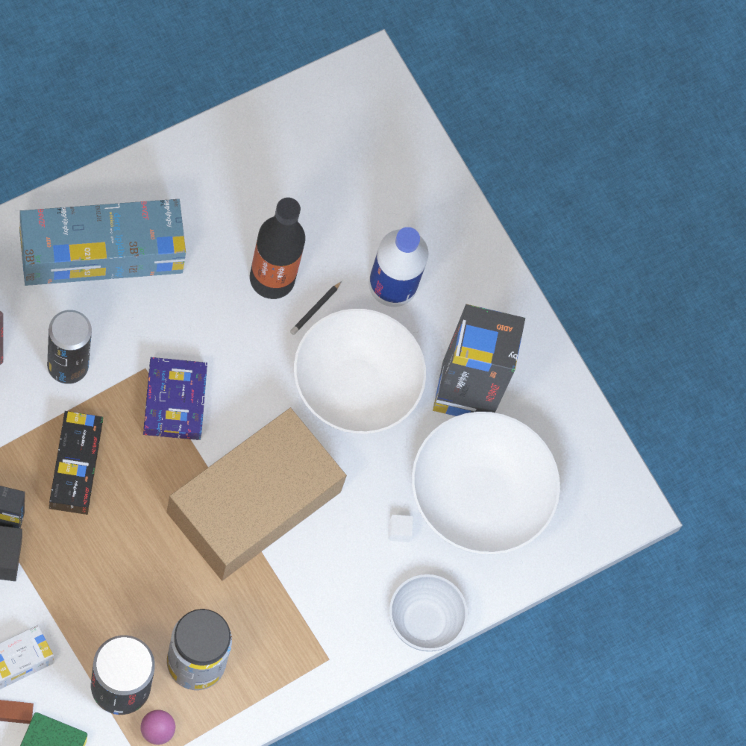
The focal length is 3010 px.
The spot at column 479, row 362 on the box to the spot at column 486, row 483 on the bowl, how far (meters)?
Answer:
0.22 m
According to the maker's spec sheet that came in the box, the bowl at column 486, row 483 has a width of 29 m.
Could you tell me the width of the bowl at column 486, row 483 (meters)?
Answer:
It looks closer to 0.19 m, so I'd double-check that 29 m.
